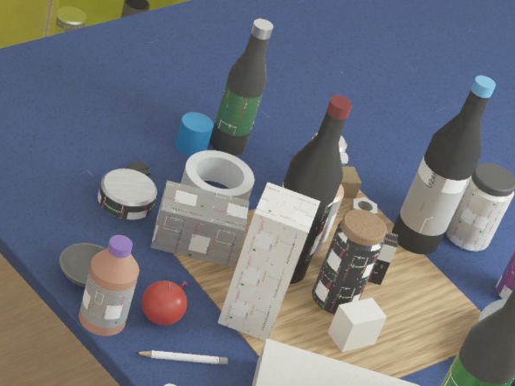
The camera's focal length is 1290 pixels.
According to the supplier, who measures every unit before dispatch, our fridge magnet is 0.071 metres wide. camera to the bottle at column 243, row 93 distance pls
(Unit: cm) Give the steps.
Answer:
True span: about 5.7 cm
Opposite edges: (227, 80), (262, 91)
Span in the image = sqrt((262 - 227)^2 + (91 - 80)^2) = 37 px
Distance = focal length * true span / span in the image = 1290 * 5.7 / 37 = 198.7 cm
